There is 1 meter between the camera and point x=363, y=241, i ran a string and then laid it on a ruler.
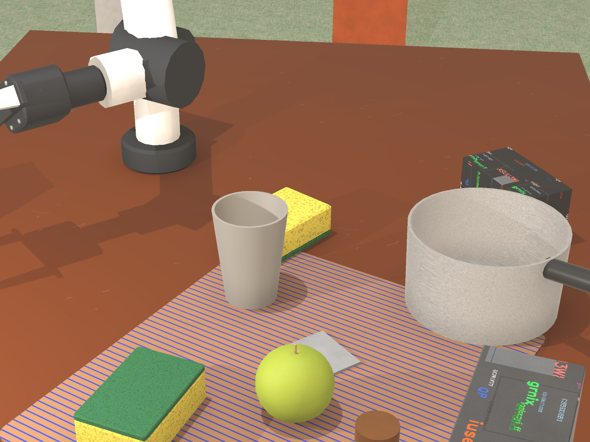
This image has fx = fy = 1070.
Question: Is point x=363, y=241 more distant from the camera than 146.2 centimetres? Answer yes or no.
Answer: no

